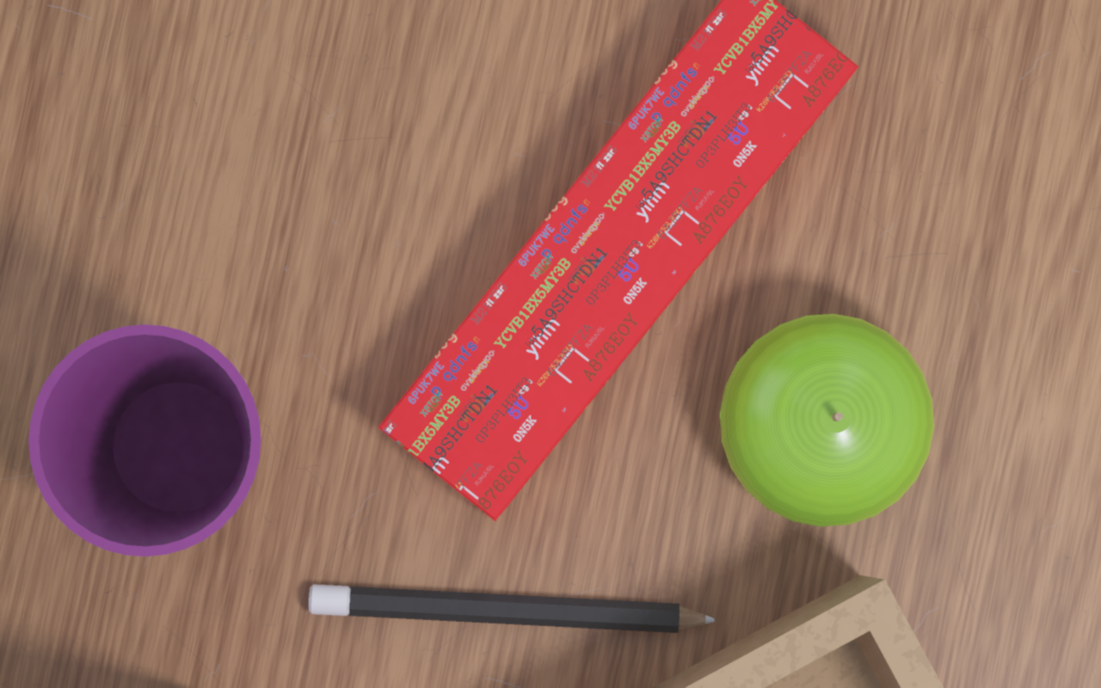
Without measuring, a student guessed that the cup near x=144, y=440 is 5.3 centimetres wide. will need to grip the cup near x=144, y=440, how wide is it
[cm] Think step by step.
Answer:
Distance from the camera ≈ 98.7 cm
Edges: (63, 359), (226, 521)
Size in pixels = √((226 - 63)² + (521 - 359)²) = 230 px
Focal length ≈ 3300 px
Actual size = distance from the camera · size in pixels / focal length = 98.7 · 230 / 3300 = 6.9 cm
